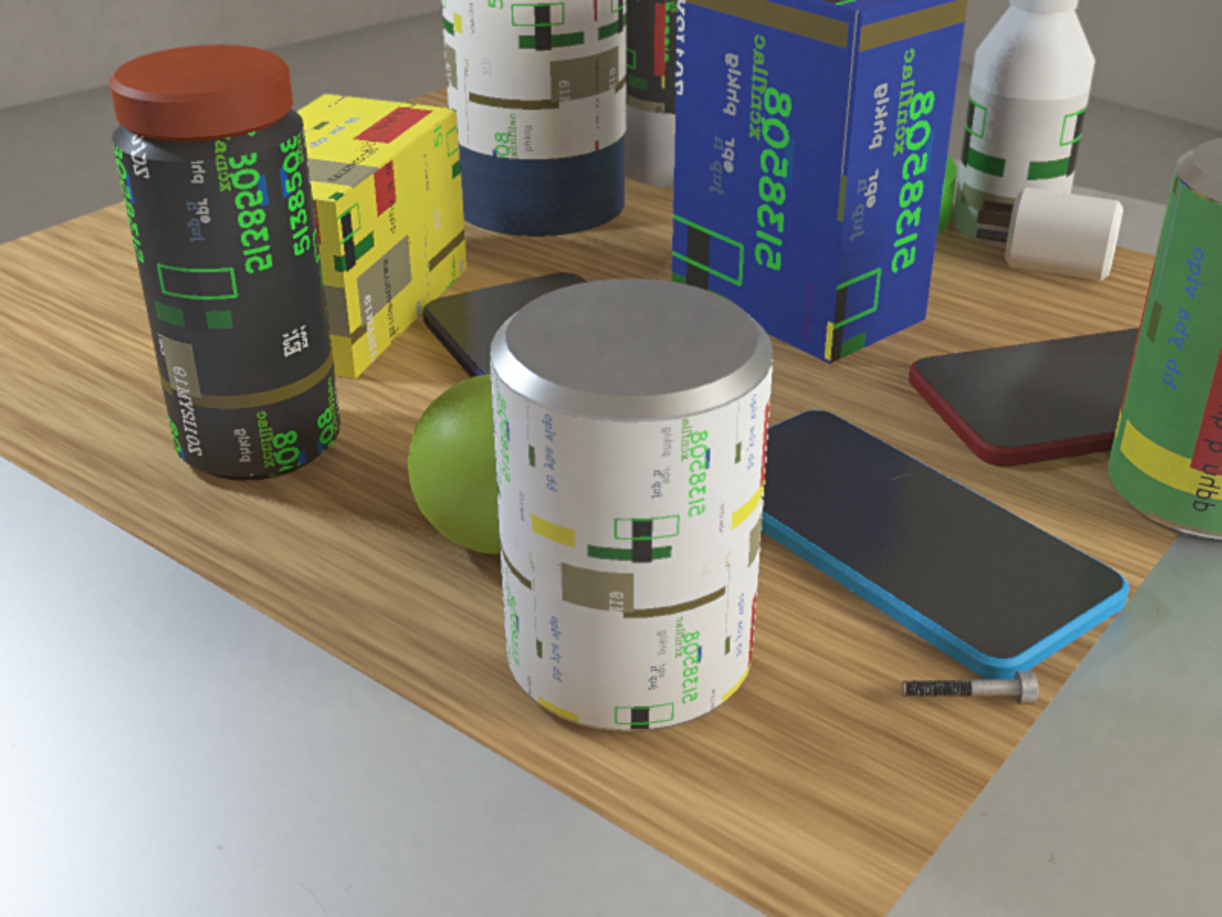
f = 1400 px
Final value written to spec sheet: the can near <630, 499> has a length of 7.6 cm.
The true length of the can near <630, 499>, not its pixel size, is 7.6 cm.
